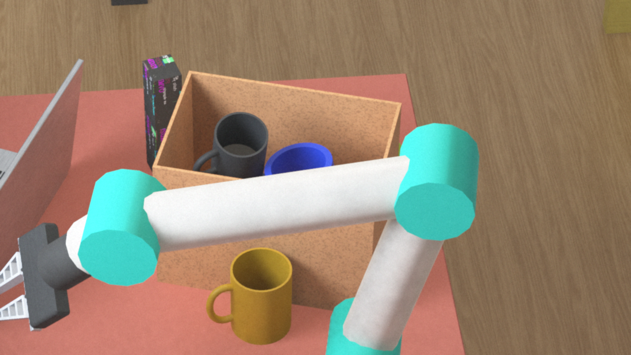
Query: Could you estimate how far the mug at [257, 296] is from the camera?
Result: Close to 2.89 m.
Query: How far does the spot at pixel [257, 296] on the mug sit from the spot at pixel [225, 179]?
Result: The distance is about 0.16 m.
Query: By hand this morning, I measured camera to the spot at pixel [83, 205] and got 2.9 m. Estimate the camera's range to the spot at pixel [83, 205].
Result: From what you told me, 2.9 m.
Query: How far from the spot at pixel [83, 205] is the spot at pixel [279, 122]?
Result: I get 0.3 m.
